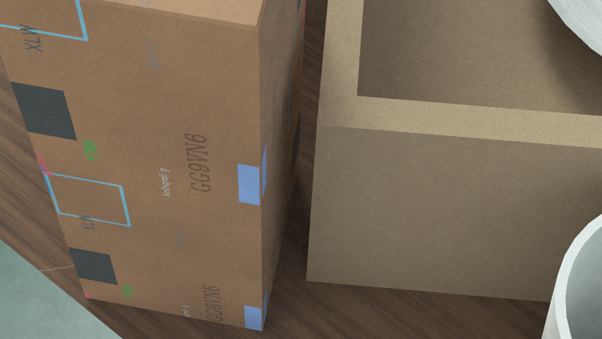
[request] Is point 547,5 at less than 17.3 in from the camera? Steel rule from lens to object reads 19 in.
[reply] No
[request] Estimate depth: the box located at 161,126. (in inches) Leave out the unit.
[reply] 11.9
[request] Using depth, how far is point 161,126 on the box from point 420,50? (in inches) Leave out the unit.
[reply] 7.5
